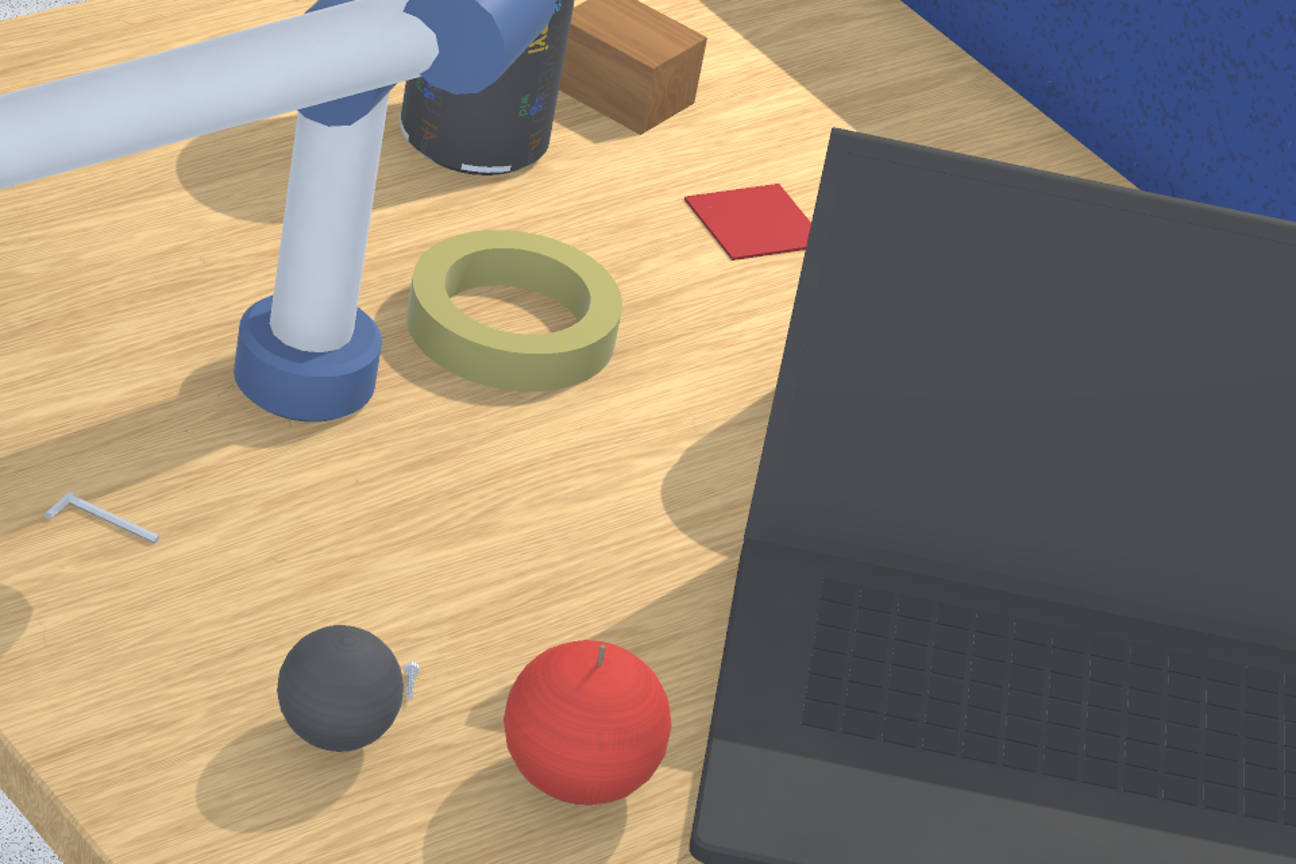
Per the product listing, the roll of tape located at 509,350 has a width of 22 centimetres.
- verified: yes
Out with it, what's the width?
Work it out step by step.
Physical span = 22.0 cm (your figure)
There's nothing to calculate: the width is 22.0 cm.
